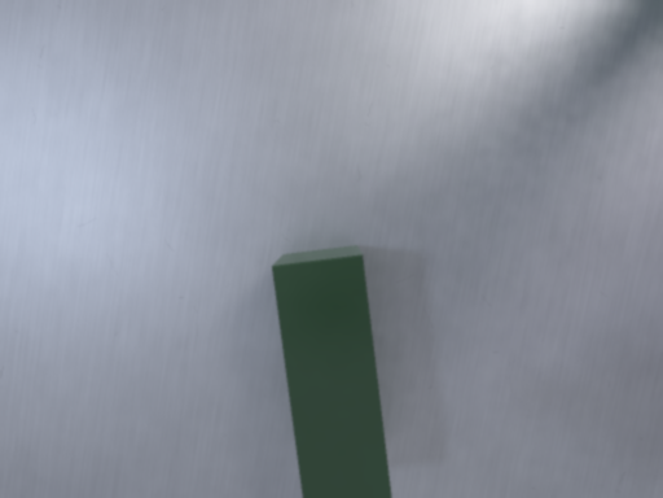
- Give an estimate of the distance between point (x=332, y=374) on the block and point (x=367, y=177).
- About 0.103 meters
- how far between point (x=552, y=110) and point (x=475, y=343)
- About 0.124 meters
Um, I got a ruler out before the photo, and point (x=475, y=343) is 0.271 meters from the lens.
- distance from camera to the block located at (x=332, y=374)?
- About 0.218 meters
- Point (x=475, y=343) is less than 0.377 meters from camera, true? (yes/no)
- Yes
